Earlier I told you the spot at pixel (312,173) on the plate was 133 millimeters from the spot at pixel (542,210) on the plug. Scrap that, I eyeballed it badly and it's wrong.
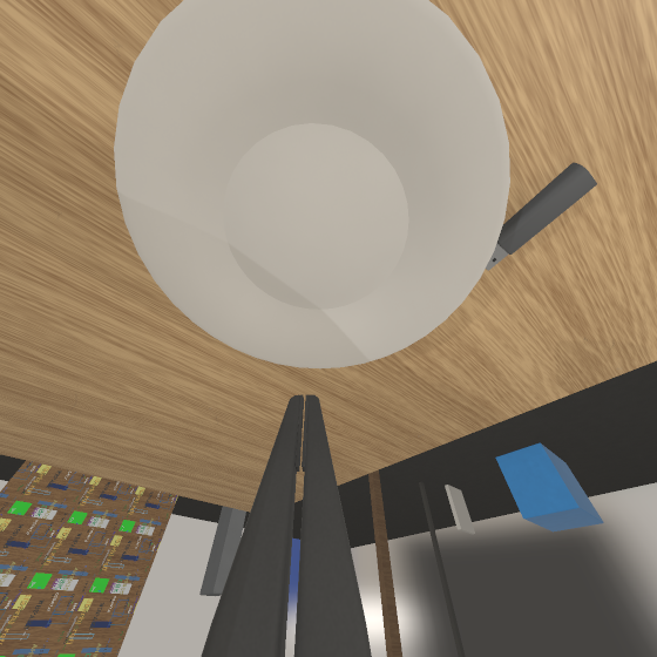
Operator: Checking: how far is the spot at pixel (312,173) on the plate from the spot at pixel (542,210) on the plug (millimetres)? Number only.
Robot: 105
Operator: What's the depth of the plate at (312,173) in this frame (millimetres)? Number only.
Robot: 117
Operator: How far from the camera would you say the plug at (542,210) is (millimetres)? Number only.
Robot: 121
